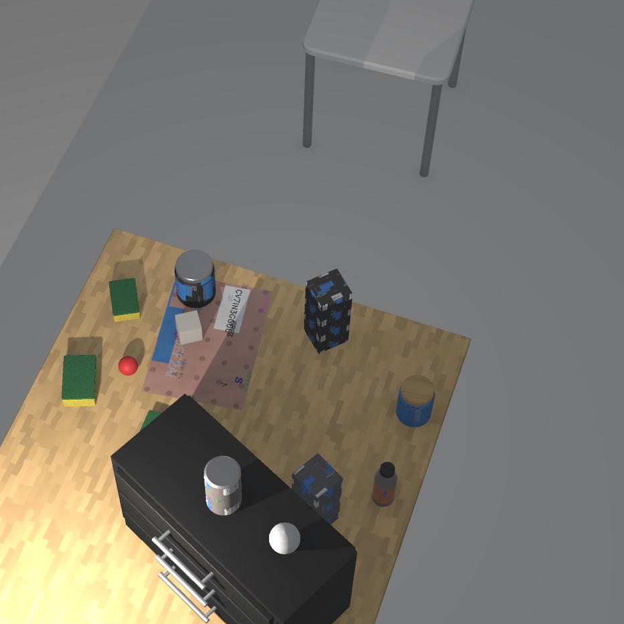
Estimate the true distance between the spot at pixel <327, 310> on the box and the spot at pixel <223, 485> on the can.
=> 0.6 m
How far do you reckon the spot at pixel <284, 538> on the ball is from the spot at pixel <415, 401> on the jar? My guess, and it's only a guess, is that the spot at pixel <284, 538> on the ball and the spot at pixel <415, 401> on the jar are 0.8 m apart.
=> 0.5 m
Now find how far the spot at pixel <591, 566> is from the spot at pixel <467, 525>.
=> 0.3 m
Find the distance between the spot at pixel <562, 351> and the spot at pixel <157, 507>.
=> 1.8 m
